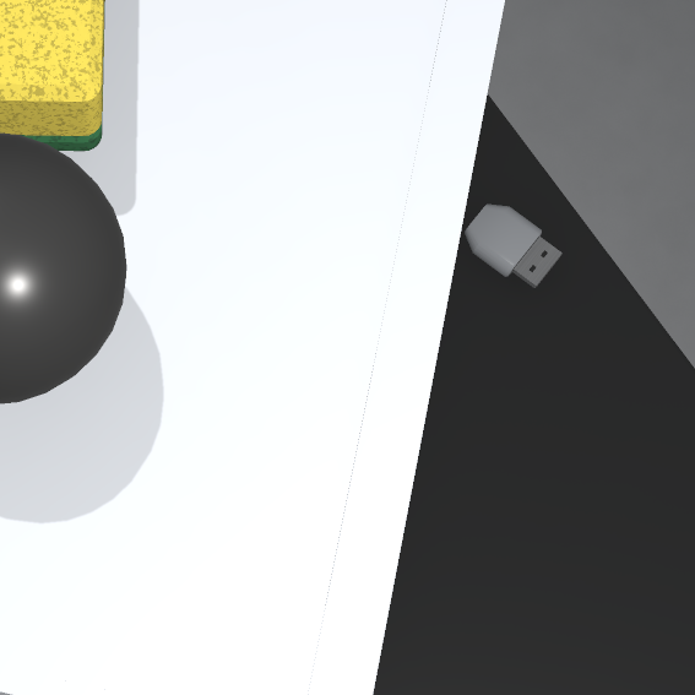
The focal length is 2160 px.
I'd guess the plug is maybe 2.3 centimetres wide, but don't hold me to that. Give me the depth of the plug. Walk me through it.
True size ≈ 1.9 cm
Edge pixels: (494, 268), (529, 221)
Apparent size = √((529 - 494)² + (268 - 221)²) = 59 px
Distance = focal length · true size / apparent size = 2160 · 1.9 / 59 = 69.6 cm
